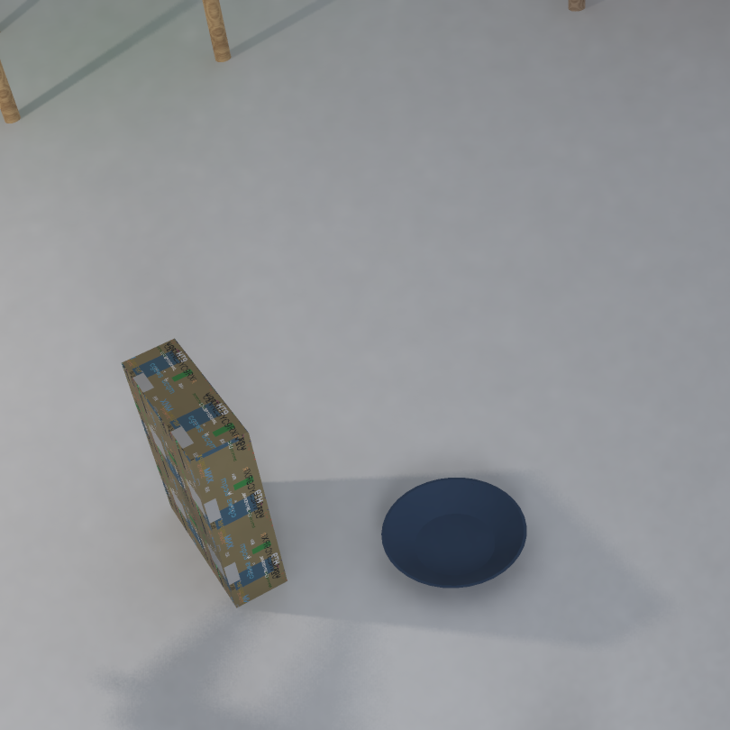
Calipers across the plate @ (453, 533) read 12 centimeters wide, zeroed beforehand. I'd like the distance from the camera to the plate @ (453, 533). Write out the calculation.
Physical size = 12.0 cm (your figure)
Edges: (381, 533), (525, 533)
Apparent size = 525 - 381 = 144 px
Focal length: about 1170 px
Depth = focal length * physical size / apparent size = 1170 * 12.0 / 144 = 97.5 cm
